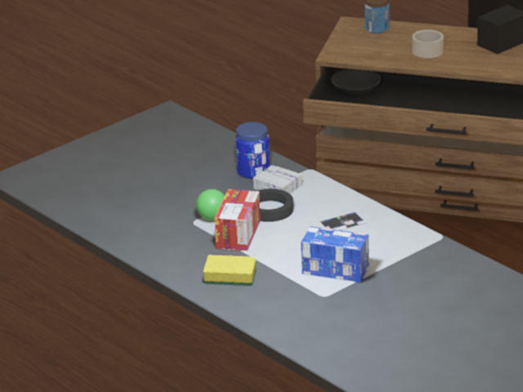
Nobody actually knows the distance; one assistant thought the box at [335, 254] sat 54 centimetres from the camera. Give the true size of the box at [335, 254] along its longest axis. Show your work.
Depth ~ 438.0 cm
Edge pixels: (300, 249), (368, 258)
Size in pixels = sqrt((368 - 300)**2 + (258 - 249)**2) = 69 px
Focal length ~ 2150 px
Actual size = depth * size in pixels / focal length = 438.0 * 69 / 2150 = 14.1 cm
